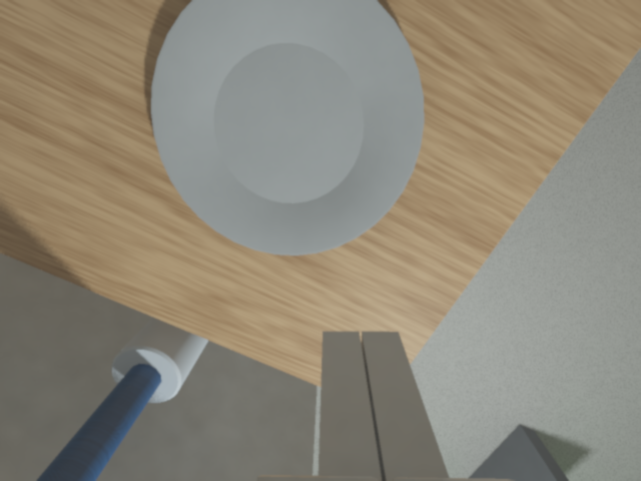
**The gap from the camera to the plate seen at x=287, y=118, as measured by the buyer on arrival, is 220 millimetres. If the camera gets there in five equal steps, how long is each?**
44 millimetres

